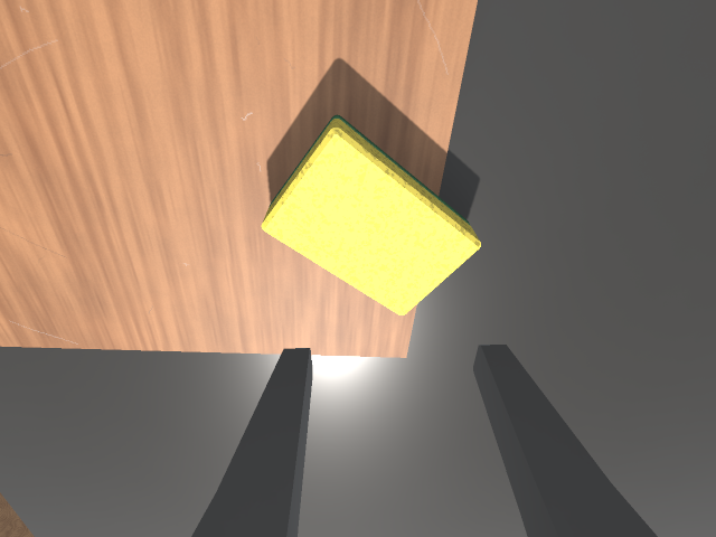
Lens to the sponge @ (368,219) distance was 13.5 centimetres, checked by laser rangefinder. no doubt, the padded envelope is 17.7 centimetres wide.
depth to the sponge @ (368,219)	13.5 centimetres
